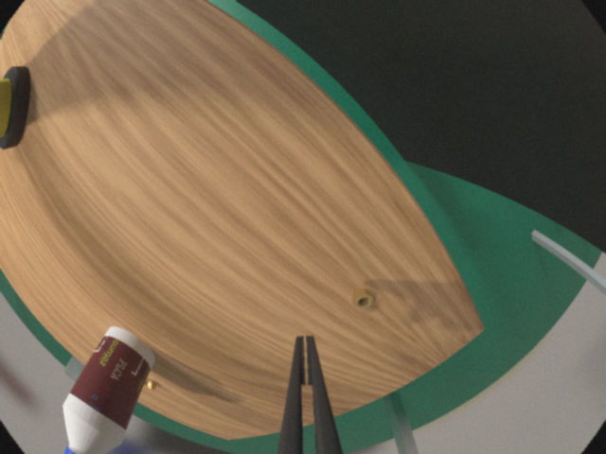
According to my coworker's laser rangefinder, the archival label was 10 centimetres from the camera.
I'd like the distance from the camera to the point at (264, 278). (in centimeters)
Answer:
Close to 14.3 centimetres.
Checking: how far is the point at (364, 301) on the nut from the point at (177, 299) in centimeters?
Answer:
Around 14.2 centimetres, point to point.
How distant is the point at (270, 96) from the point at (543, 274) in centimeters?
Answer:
Estimated: 233.2 centimetres.
